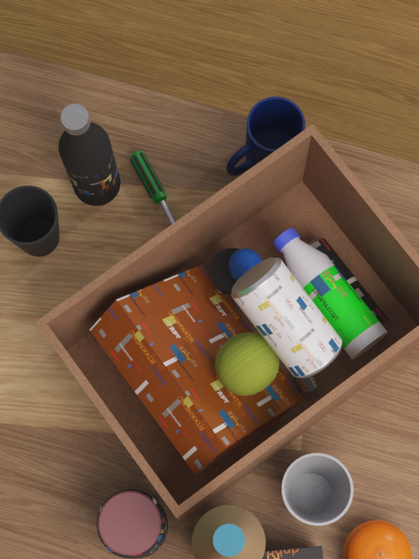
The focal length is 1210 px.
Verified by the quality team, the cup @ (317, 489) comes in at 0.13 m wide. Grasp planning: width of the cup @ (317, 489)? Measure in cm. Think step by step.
True size = 13.0 cm (from the question)
There's nothing to calculate: the width is 13.0 cm.
